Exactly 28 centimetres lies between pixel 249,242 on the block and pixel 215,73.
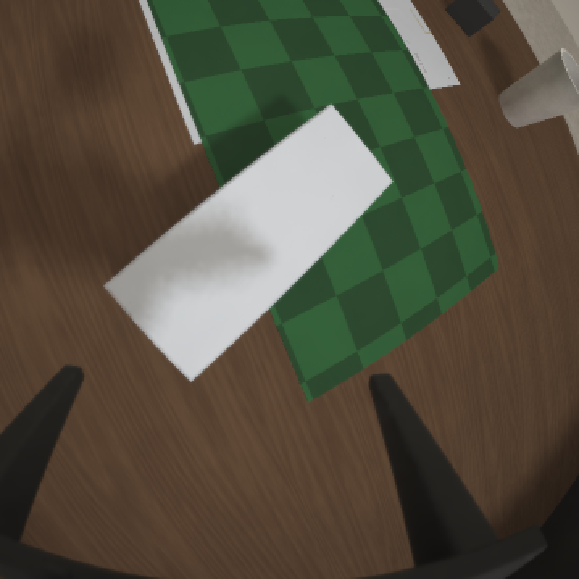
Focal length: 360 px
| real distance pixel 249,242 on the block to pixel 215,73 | 28 centimetres |
